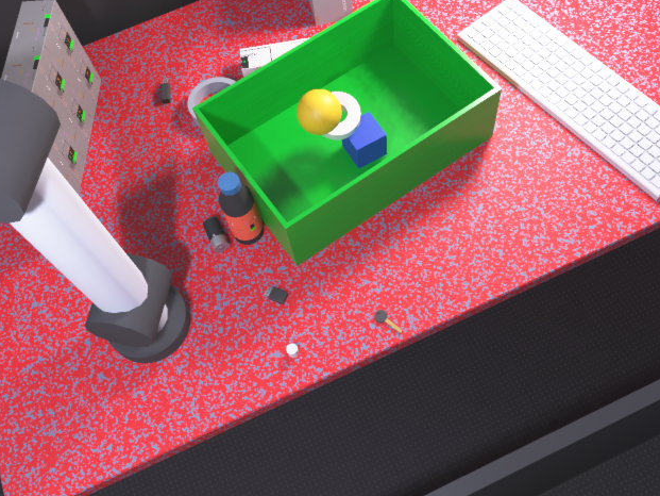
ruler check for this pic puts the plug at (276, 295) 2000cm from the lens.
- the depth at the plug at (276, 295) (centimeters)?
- Roughly 105cm. The 2000cm figure must have the wrong number or unit.
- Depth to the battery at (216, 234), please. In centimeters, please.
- Looks like 108cm.
